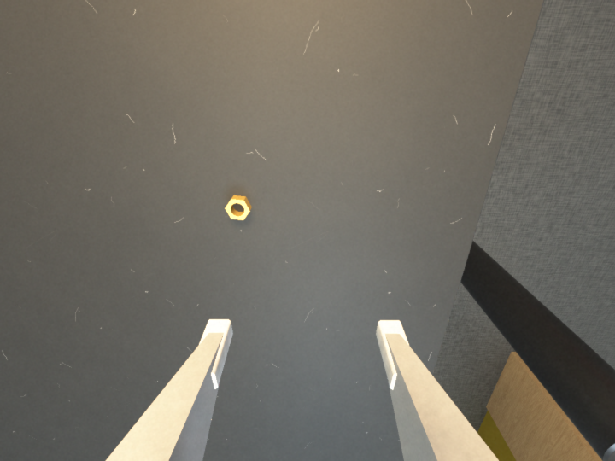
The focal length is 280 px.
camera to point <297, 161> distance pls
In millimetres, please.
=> Around 204 millimetres.
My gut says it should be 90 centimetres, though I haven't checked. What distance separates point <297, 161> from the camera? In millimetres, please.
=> I'd say 204 millimetres.
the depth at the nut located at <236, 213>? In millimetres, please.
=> Maybe 217 millimetres.
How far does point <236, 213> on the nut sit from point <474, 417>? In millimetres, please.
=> About 2362 millimetres apart.
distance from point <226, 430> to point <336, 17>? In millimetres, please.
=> Straight line: 434 millimetres.
